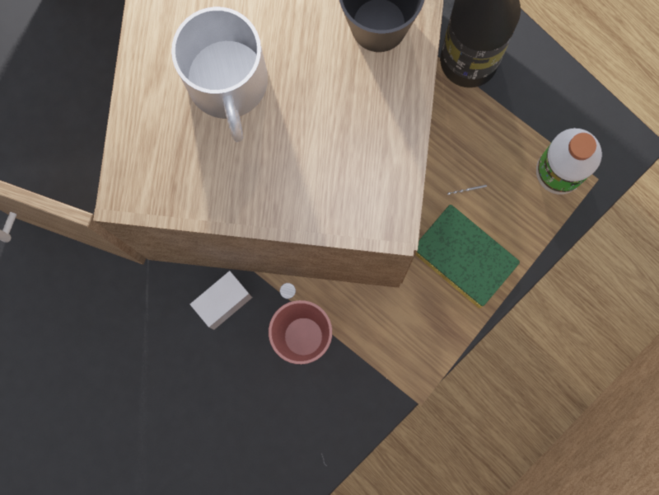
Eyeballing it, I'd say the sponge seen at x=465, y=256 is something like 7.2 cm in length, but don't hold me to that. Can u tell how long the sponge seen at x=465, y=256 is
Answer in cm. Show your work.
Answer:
Depth ≈ 137.2 cm
Edges: (430, 227), (500, 285)
Apparent size = √((500 − 430)² + (285 − 227)²) = 91 px
Focal length ≈ 1120 px
True size = depth × apparent size / focal length = 137.2 × 91 / 1120 = 11.1 cm
